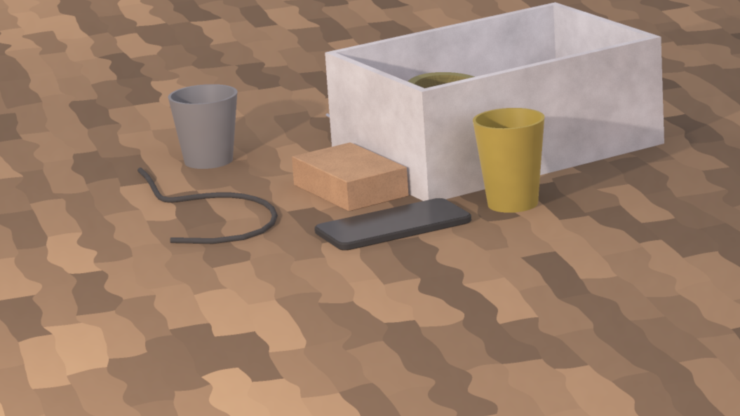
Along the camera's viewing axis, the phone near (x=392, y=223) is 8.5 ft out.
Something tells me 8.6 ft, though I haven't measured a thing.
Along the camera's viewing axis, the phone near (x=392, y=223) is 8.5 ft out.
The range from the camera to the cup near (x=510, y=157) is 8.5 ft.
